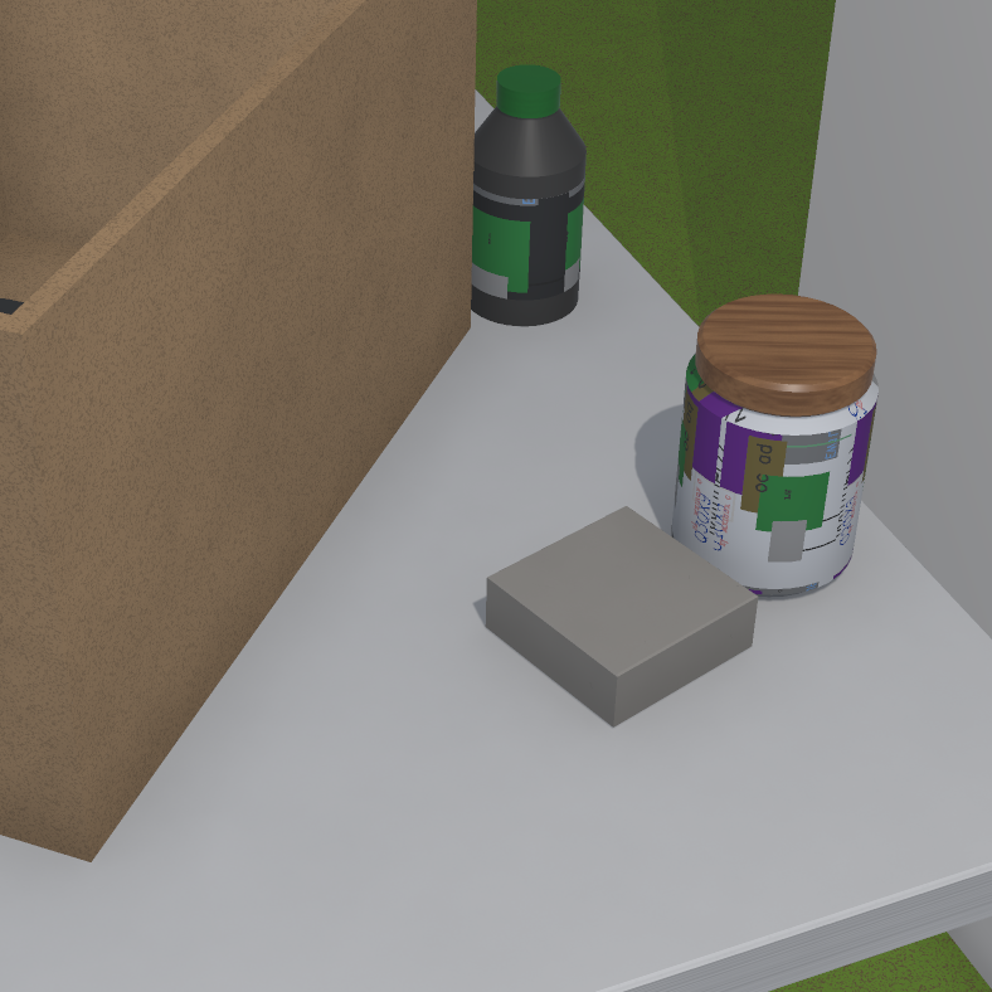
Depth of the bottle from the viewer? about 98.8 centimeters
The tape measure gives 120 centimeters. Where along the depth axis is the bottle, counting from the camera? 120 centimeters
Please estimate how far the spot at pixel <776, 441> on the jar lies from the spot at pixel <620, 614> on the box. about 10.9 centimeters
